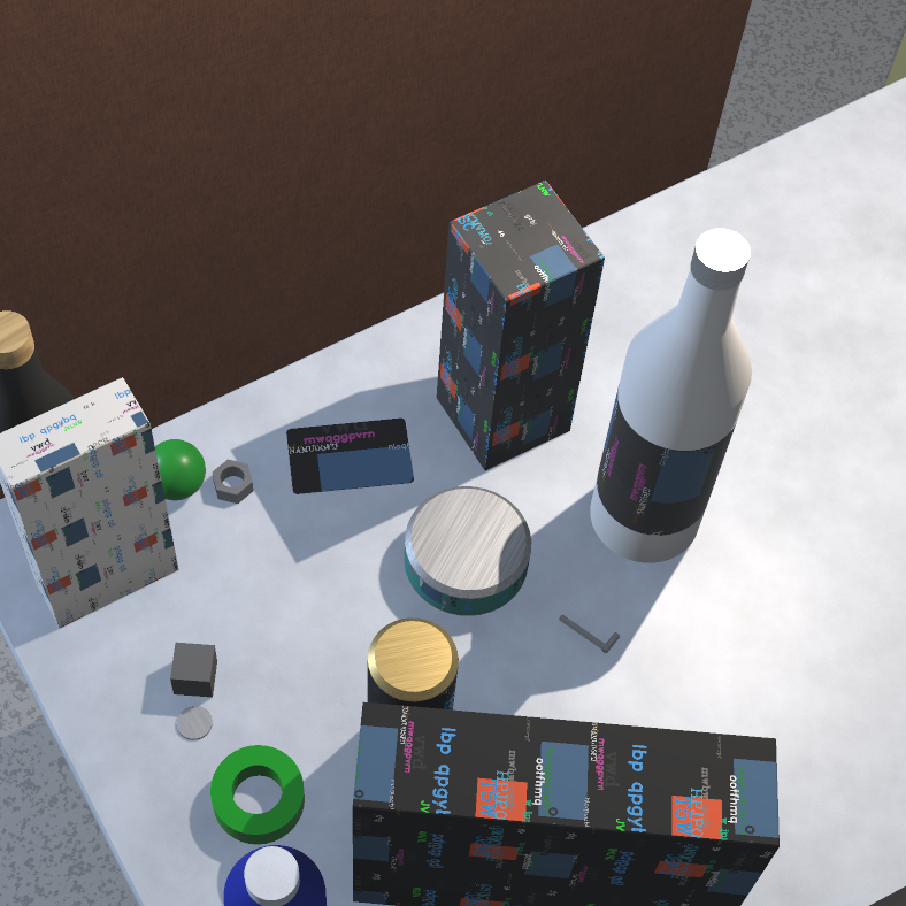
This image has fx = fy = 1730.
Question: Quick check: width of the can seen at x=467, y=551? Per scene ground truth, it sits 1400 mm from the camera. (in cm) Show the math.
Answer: Depth ≈ 140.0 cm (given)
Edges: (405, 551), (530, 551)
Size in pixels = 530 - 405 = 125 px
Physical size = depth * size in pixels / focal length = 140.0 * 125 / 1730 = 10.1 cm
